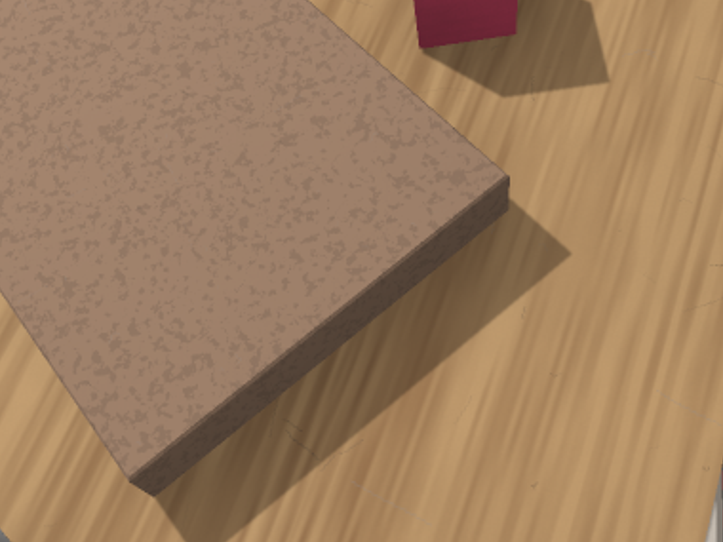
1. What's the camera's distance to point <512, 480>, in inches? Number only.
9.1
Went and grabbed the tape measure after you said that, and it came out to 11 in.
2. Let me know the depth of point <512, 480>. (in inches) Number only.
11
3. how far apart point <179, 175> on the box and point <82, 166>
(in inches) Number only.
1.5
